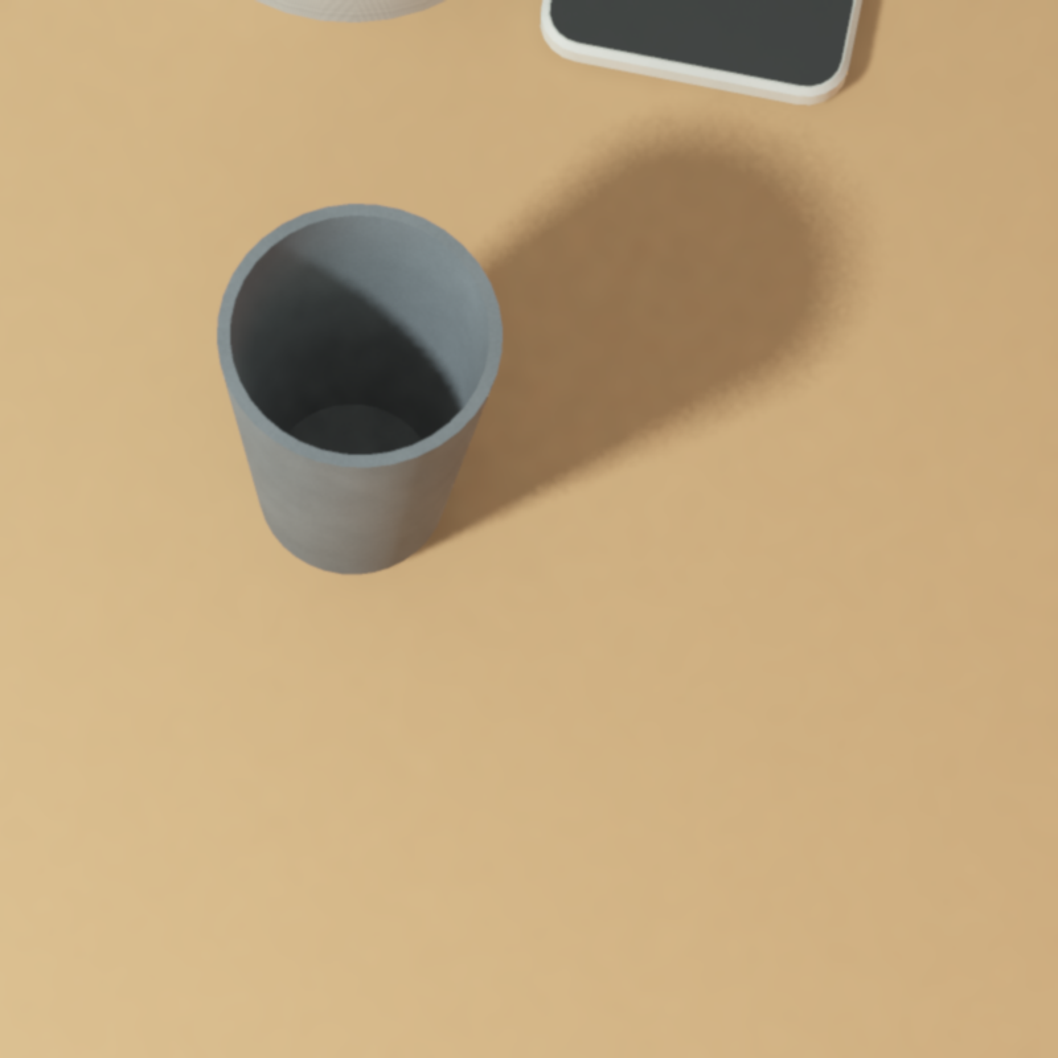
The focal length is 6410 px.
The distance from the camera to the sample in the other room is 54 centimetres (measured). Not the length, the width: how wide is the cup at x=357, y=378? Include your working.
Distance: about 146.0 cm
Opposite edges: (216, 333), (473, 433)
Size in the image = sqrt((473 - 216)^2 + (433 - 333)^2) = 276 px
Real size = distance * size in the image / focal length = 146.0 * 276 / 6410 = 6.3 cm
